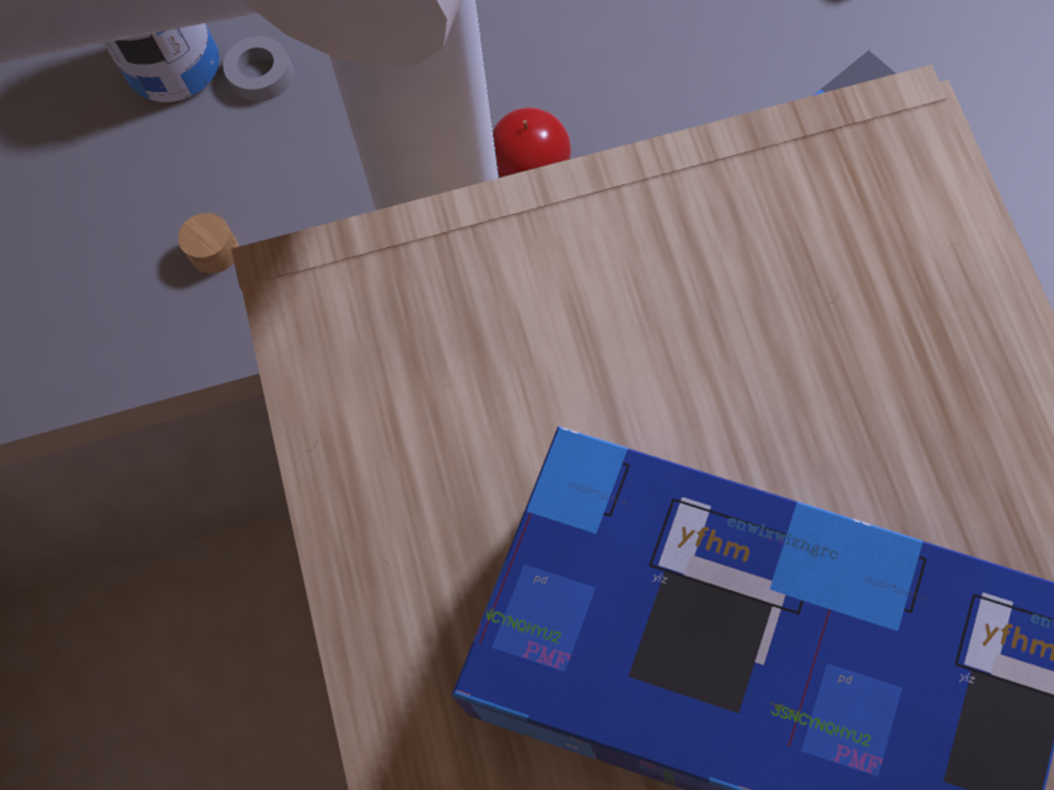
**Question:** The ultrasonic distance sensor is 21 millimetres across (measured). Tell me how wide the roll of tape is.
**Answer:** 55 millimetres

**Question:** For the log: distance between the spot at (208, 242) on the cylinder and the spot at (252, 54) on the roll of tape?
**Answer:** 200 millimetres

